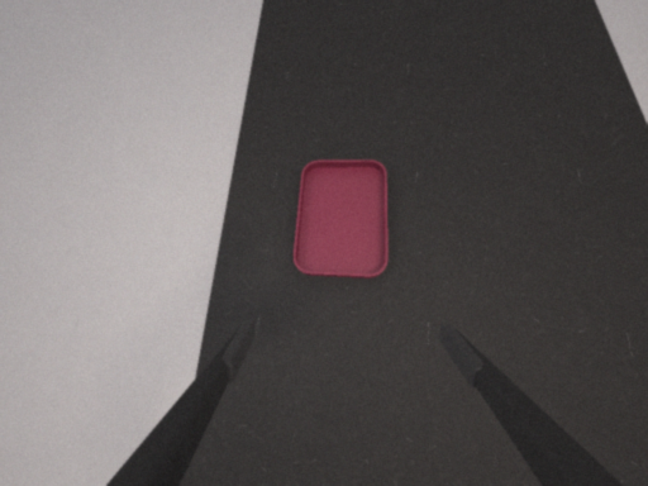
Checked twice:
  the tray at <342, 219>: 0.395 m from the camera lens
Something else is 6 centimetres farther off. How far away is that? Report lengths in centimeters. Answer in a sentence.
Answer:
Going by the figure you gave, it's 45.5 centimetres.
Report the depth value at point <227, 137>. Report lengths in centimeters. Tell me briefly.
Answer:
133.8 centimetres.
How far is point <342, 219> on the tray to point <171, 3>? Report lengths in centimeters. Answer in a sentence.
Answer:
It comes to 251.6 centimetres.
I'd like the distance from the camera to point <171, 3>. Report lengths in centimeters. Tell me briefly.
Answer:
176.3 centimetres from the camera.
